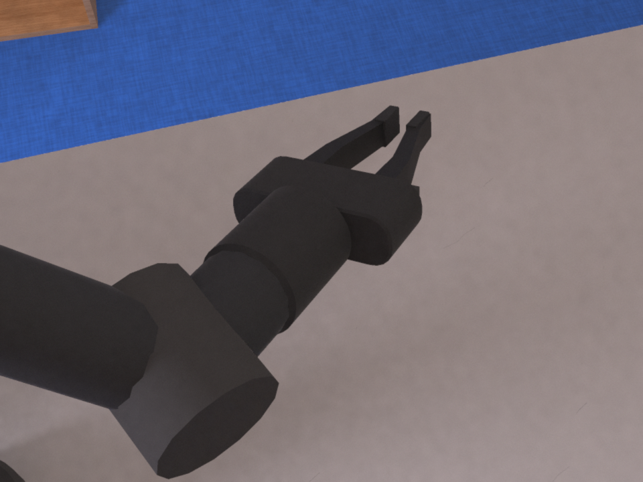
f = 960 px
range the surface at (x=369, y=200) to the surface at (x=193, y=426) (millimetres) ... 193
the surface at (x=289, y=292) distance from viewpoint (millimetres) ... 532
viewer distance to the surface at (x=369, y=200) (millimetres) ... 585
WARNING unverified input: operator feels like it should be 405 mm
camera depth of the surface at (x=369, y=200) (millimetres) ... 585
